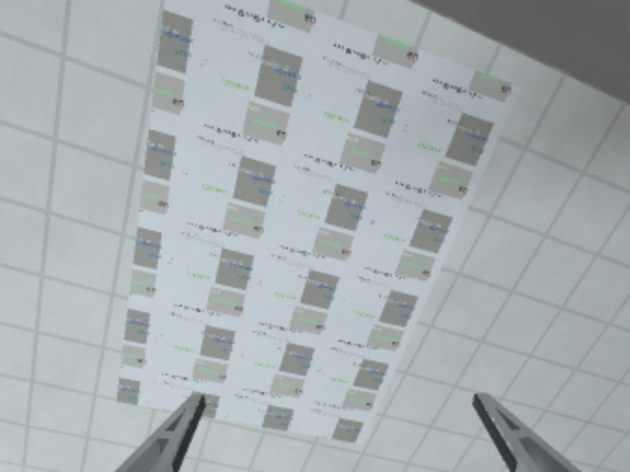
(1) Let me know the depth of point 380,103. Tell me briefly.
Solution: That's 240mm.
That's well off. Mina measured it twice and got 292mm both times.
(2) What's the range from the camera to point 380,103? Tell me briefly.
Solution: 292mm, as you mentioned.
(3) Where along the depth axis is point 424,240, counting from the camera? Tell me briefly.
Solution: 325mm.
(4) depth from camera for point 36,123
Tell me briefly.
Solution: 281mm.
